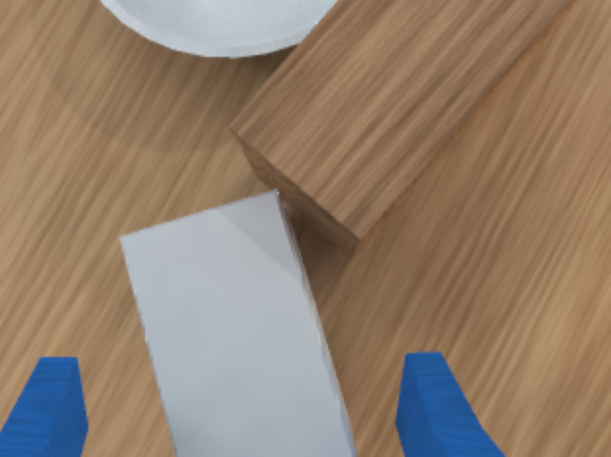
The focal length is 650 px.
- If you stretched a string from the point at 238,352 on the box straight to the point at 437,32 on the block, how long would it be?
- ~3.3 inches
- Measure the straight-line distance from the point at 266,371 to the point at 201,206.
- ~2.8 inches
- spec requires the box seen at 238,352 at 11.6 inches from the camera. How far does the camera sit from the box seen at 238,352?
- ~5.9 inches
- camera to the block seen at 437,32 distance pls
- ~5.6 inches
